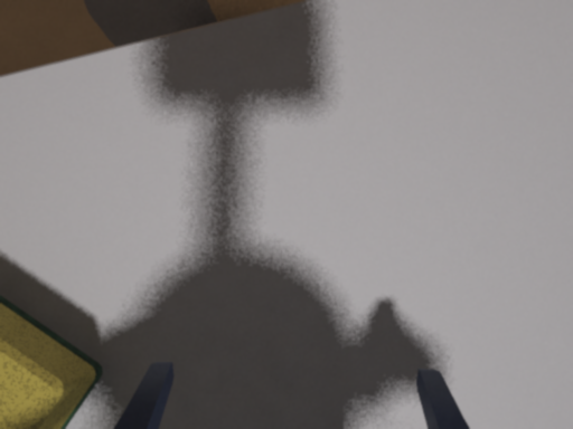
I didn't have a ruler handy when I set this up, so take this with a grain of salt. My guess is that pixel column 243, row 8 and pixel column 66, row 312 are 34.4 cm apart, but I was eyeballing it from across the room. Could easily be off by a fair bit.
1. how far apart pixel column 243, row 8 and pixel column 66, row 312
Roughly 26 cm.
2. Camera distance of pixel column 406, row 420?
Roughly 17 cm.
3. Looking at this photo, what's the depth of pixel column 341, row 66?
Roughly 19 cm.
